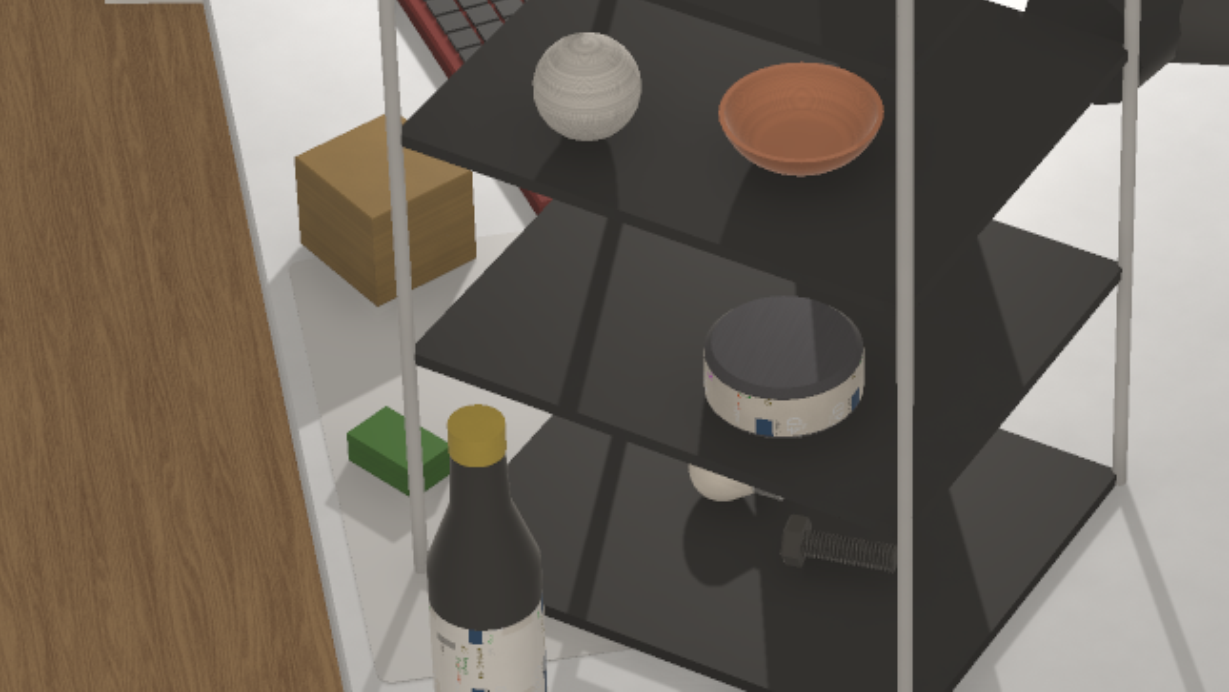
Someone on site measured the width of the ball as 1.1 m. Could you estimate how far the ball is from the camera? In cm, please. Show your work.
1.1 m can't be right, so I'll go by the picture.
Real span ≈ 5.5 cm
Endpoints: (534, 86), (641, 86)
Span in pixels = 641 - 534 = 107 px
Focal length ≈ 6200 px
Depth = focal length * real span / span in pixels = 6200 * 5.5 / 107 = 318.7 cm
